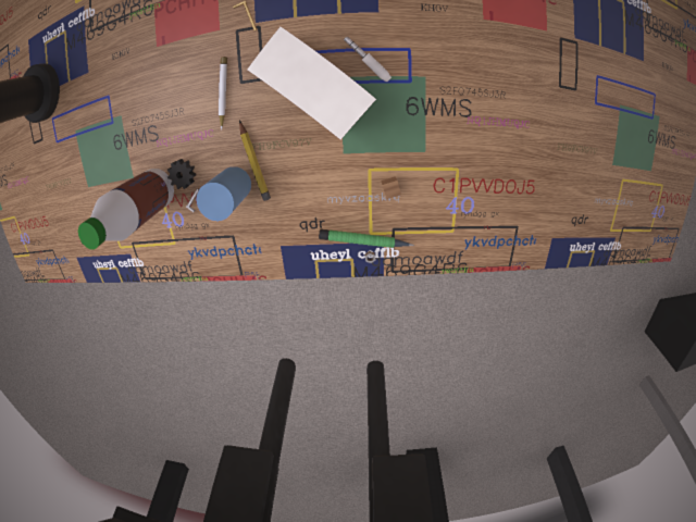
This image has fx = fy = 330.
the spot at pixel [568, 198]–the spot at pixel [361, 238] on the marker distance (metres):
0.293
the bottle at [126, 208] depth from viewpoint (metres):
0.292
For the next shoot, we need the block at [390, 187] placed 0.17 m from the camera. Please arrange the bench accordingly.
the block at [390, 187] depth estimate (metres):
0.369
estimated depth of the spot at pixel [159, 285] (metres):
1.435
